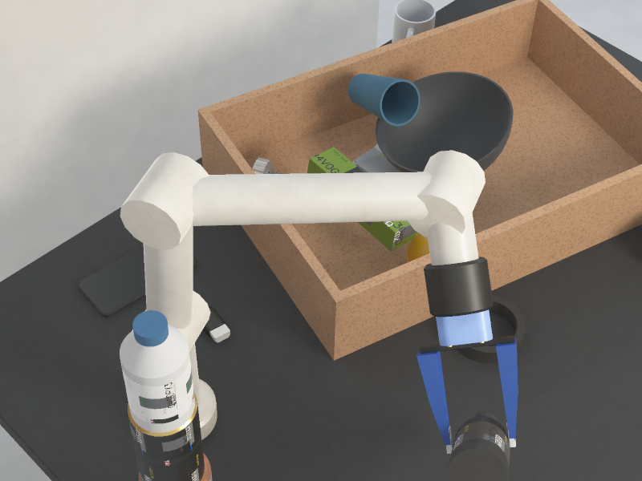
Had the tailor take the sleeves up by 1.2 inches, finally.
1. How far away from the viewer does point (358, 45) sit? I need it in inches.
Approximately 94.3 inches.
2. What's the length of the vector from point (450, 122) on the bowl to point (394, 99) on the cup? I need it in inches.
It comes to 4.1 inches.
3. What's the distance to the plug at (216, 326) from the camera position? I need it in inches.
I'd estimate 59.4 inches.
